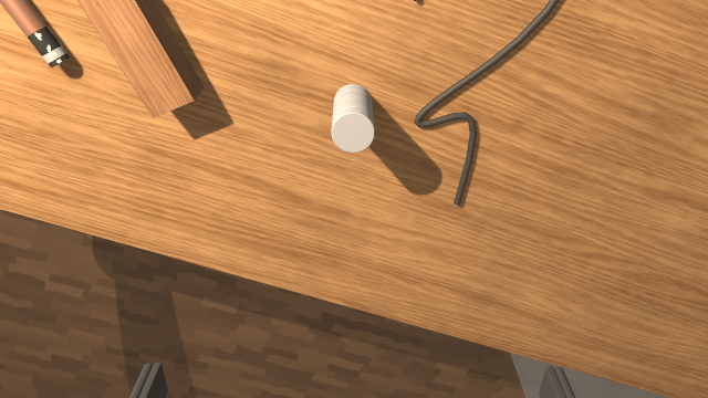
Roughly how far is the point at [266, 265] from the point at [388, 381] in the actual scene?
about 1370 mm
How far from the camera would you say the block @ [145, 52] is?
about 337 mm
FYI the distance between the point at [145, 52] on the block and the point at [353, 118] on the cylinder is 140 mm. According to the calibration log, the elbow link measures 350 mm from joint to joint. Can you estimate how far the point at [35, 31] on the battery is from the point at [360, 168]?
about 238 mm
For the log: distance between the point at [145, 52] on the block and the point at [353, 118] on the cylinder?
140 mm
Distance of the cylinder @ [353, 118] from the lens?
about 328 mm
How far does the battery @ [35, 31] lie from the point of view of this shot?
about 343 mm
